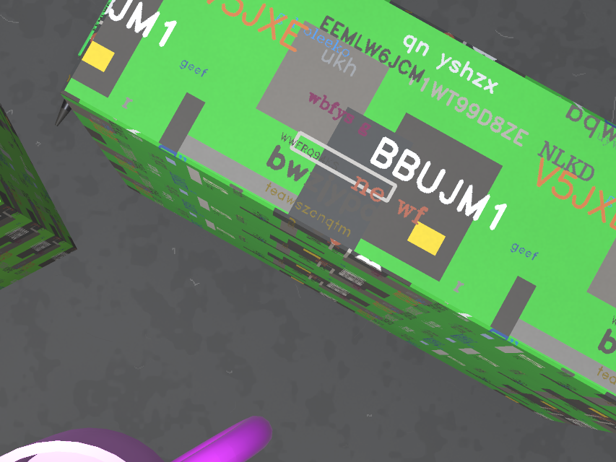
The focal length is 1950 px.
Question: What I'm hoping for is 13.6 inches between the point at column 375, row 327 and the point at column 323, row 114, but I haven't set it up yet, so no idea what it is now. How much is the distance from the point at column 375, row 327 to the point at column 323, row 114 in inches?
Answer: 9.5

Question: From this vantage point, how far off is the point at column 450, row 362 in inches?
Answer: 24.9

